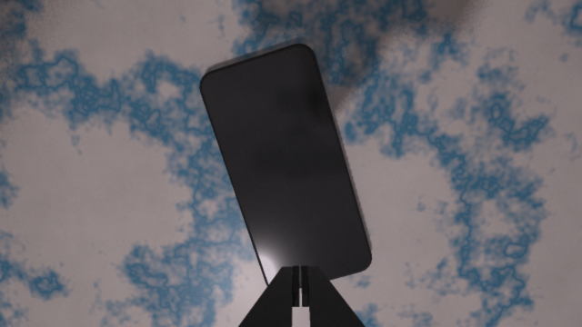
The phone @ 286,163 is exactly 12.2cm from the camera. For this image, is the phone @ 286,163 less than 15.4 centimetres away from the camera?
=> yes
